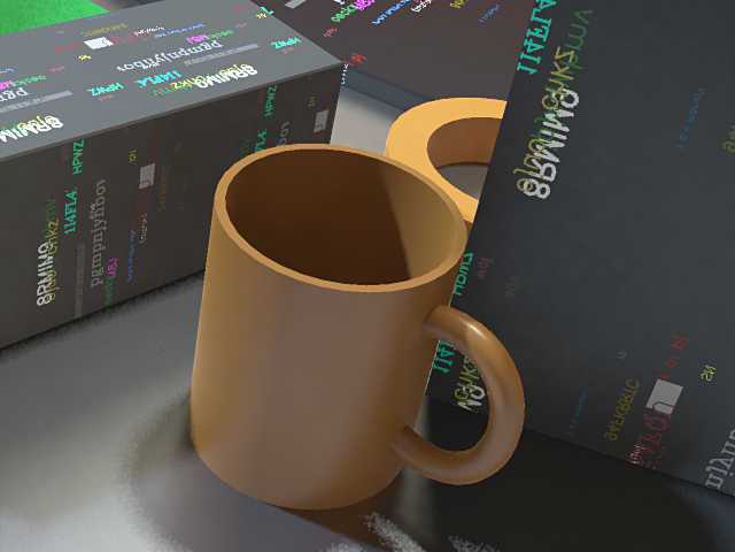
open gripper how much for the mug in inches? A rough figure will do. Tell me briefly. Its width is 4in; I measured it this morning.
4in
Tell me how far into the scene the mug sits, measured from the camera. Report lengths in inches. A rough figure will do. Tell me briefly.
It's 15in away.
